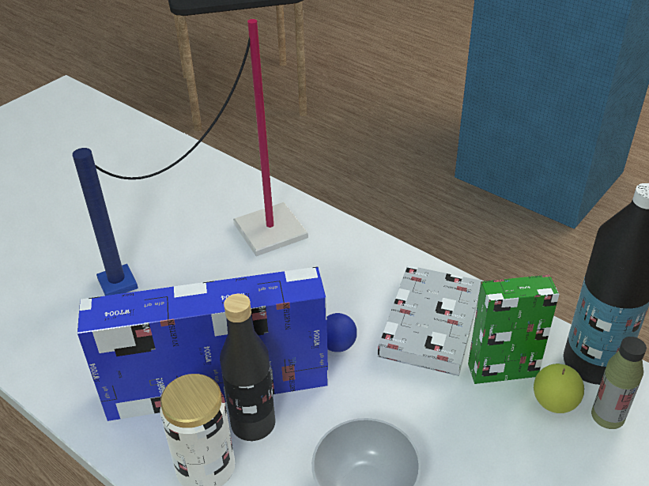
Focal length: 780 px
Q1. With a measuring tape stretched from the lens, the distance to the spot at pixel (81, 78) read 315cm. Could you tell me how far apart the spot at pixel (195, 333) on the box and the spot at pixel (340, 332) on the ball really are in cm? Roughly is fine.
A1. About 23cm.

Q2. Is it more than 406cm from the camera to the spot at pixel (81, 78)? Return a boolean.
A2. False

